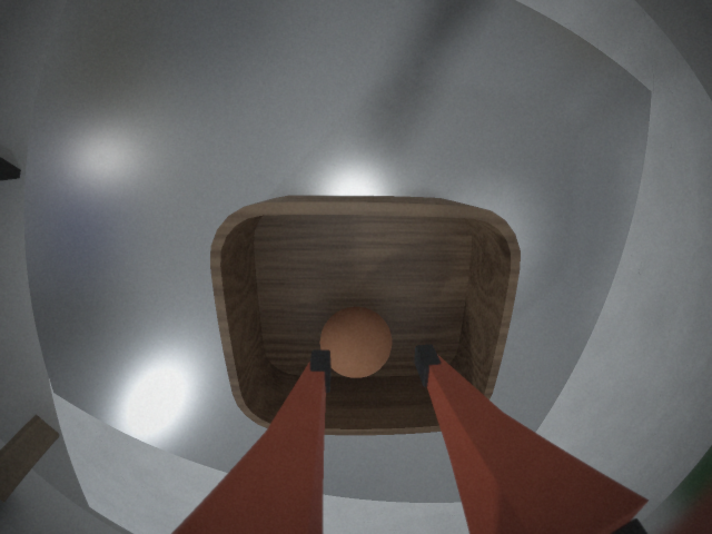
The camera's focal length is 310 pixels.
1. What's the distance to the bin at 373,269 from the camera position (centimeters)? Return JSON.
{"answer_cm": 18}
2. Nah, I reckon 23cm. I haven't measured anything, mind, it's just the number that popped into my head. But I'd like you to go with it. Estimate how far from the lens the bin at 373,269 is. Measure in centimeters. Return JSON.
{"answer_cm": 18}
